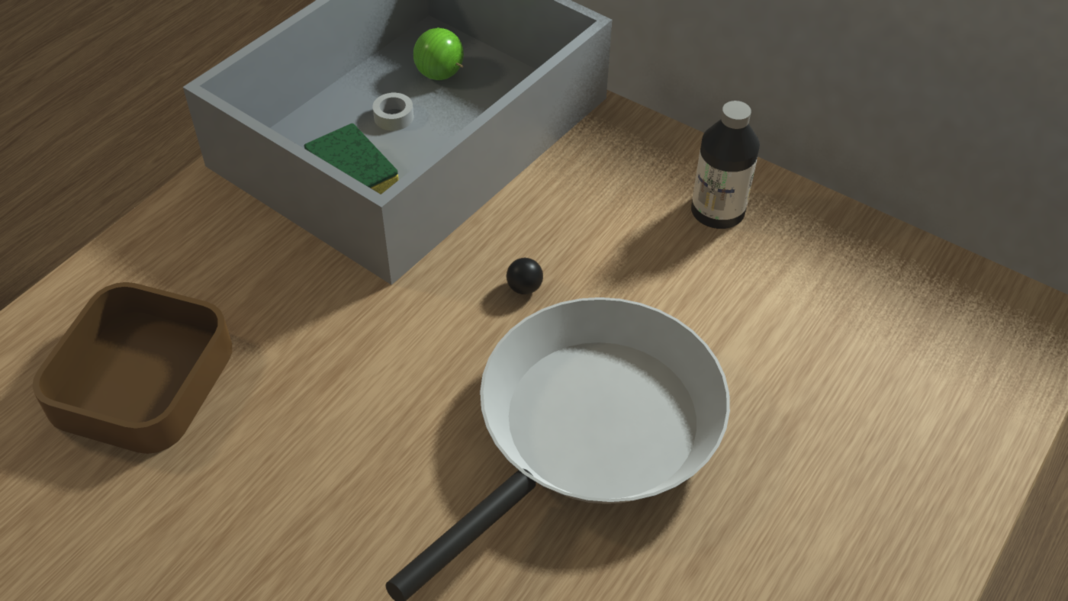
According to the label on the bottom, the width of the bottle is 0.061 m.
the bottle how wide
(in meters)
0.061
